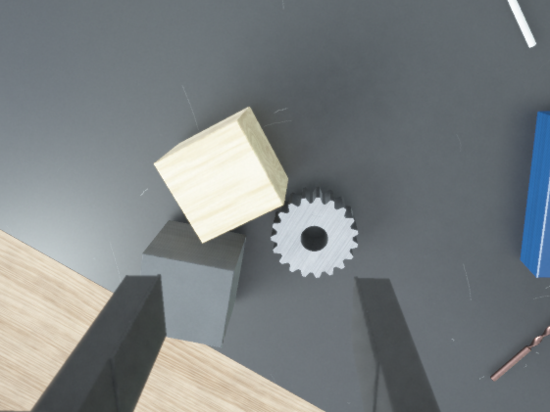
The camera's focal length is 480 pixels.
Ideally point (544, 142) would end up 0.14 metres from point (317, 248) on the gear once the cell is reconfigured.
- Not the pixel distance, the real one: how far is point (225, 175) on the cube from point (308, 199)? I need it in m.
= 0.05
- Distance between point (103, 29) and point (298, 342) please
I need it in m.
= 0.201
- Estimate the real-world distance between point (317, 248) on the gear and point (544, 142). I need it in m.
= 0.121
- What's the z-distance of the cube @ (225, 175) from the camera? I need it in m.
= 0.212
